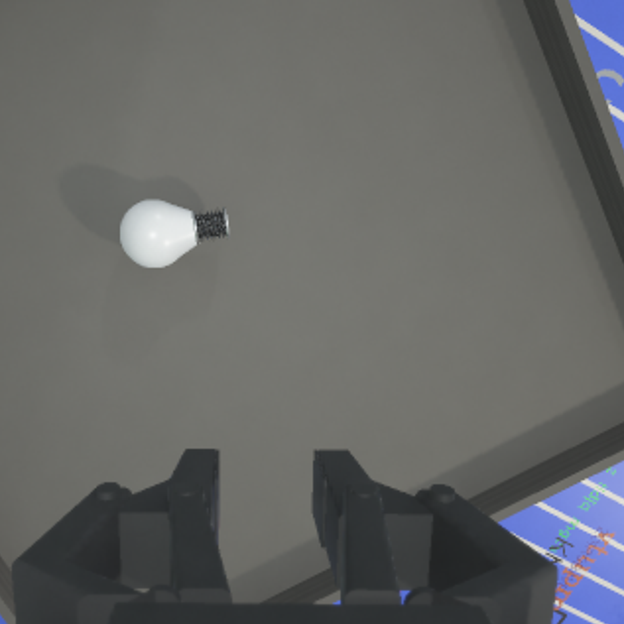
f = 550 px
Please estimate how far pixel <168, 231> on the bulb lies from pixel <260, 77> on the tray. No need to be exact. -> 7 cm.
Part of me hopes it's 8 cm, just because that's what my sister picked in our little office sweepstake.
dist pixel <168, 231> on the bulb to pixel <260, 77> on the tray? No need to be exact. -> 7 cm.
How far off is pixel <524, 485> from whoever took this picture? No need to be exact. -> 24 cm.
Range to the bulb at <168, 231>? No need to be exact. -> 18 cm.
